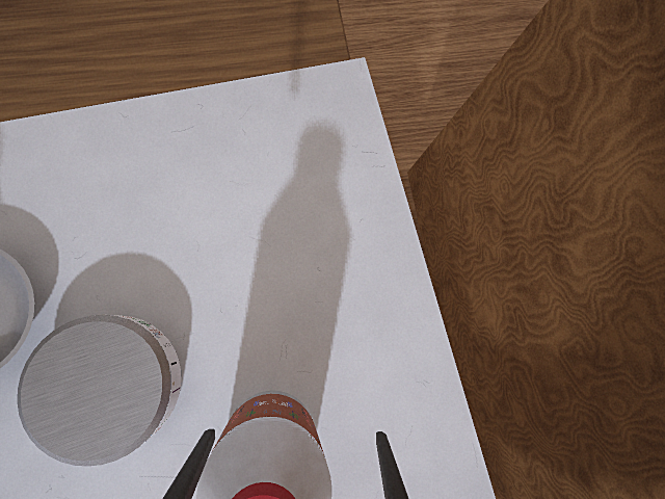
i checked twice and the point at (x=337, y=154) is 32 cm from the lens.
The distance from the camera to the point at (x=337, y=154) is 32 cm.
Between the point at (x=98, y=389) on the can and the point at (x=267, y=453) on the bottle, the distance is 13 cm.
